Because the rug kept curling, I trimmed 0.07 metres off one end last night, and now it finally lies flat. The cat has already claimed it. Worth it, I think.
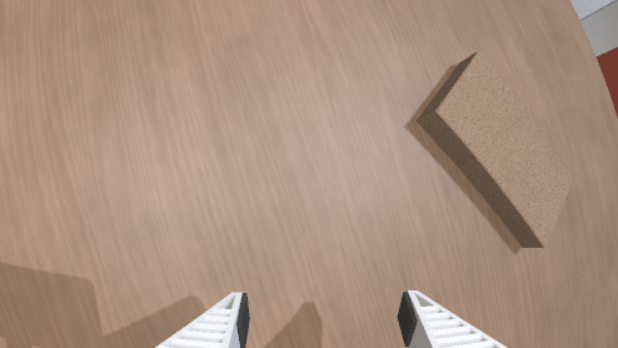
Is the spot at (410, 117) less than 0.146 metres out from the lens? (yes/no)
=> No
